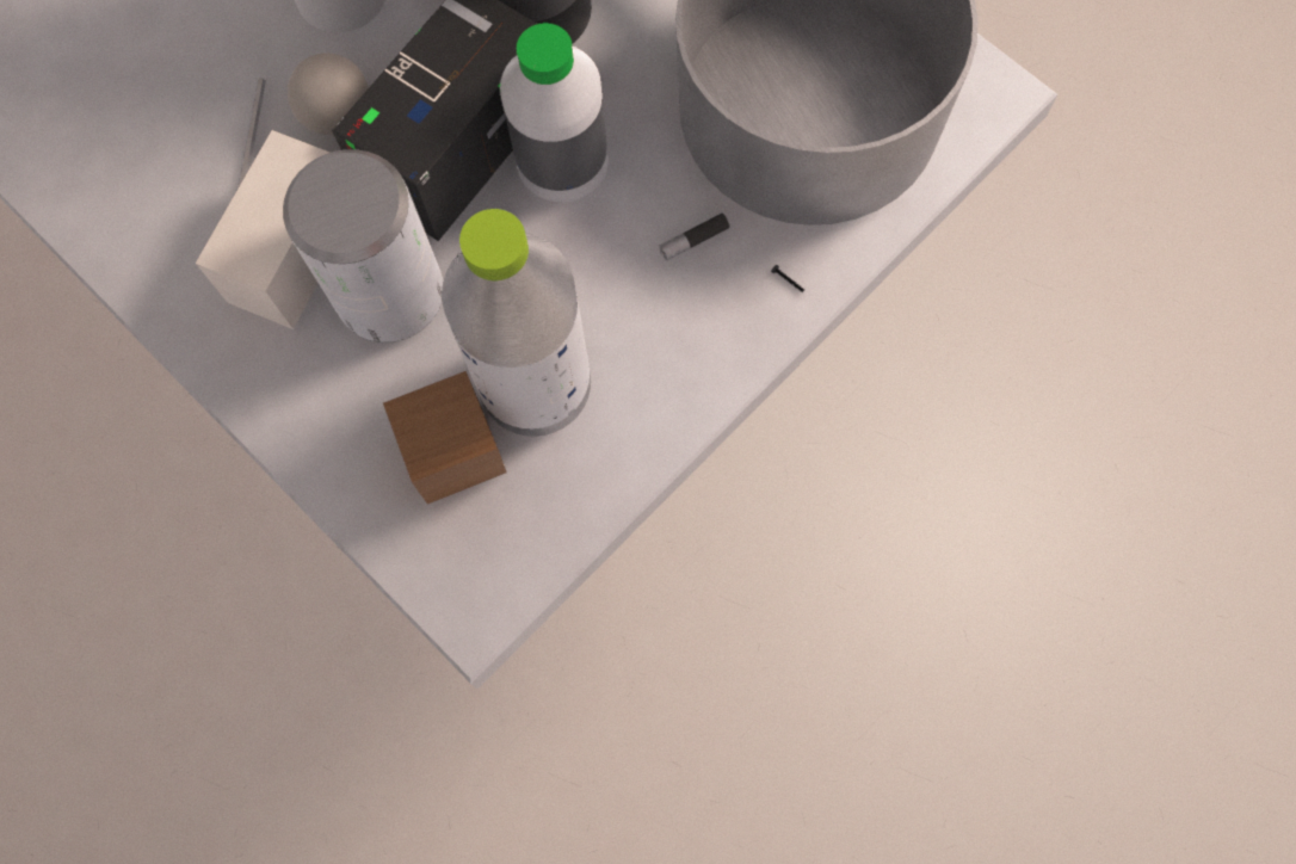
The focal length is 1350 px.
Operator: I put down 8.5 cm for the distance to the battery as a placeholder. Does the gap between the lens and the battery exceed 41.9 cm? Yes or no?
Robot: yes
